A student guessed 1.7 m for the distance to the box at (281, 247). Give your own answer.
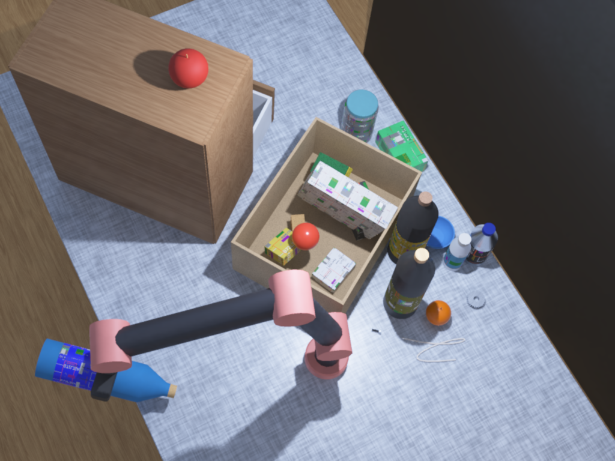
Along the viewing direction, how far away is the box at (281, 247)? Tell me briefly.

The z-distance from the camera to the box at (281, 247) is 2.14 m.

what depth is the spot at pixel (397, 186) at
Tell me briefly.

The z-distance from the camera to the spot at pixel (397, 186) is 2.26 m.

